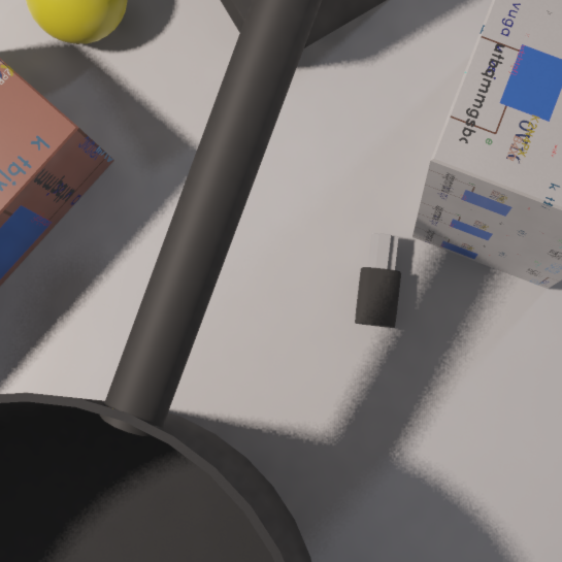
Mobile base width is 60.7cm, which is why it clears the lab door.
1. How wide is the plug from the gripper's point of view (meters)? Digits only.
0.017
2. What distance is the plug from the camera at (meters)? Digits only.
0.504
